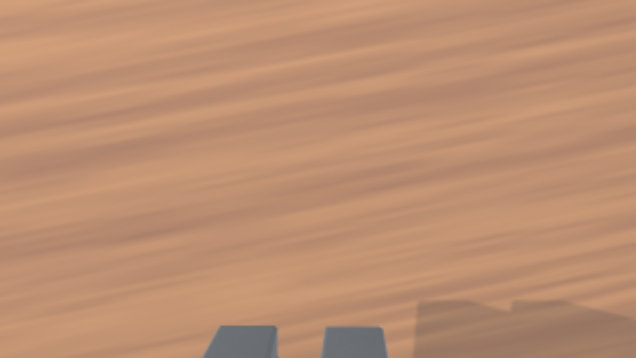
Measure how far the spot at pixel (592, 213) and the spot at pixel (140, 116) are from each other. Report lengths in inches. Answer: 3.2 in
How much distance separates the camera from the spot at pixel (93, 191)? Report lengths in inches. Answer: 5.3 in
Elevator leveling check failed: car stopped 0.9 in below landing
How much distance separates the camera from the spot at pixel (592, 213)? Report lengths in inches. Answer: 5.5 in
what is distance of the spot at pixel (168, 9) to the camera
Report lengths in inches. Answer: 5.1 in
